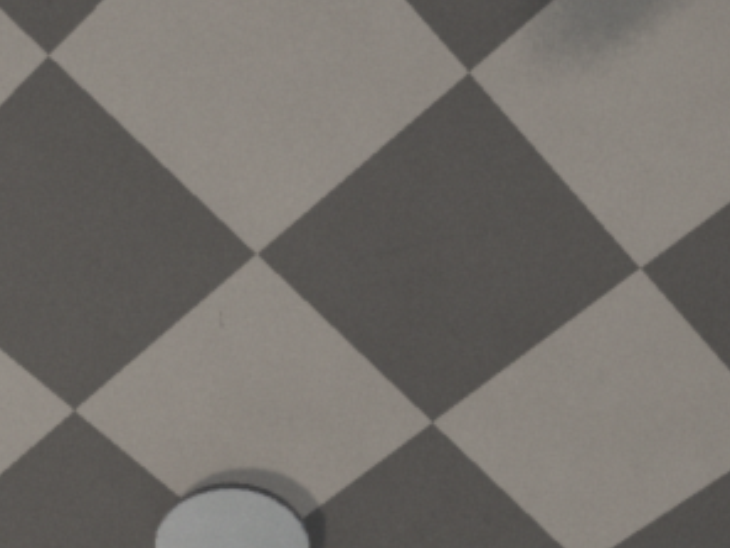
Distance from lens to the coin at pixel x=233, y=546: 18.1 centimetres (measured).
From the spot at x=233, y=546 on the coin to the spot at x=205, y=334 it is 4 centimetres.
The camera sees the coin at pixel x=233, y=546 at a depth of 18.1 centimetres.
